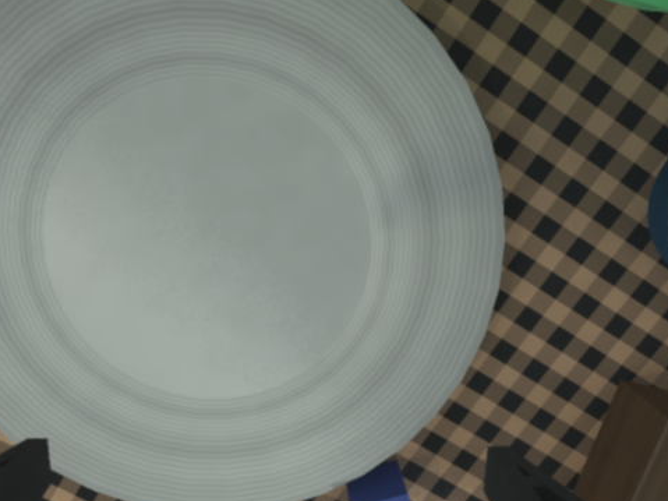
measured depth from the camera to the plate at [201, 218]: 0.236 meters
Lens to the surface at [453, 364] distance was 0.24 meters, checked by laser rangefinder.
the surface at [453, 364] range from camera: 0.24 meters
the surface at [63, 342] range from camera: 0.237 meters
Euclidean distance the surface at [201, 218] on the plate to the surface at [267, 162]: 0.035 meters
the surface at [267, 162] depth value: 0.229 meters
